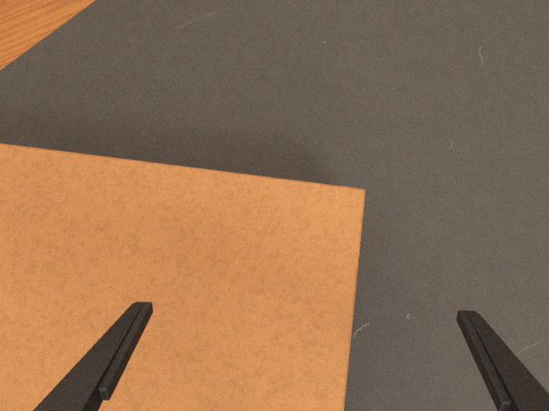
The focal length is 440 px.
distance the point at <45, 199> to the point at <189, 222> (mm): 57
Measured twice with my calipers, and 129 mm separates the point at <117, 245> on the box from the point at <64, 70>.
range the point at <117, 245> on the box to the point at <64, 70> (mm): 129
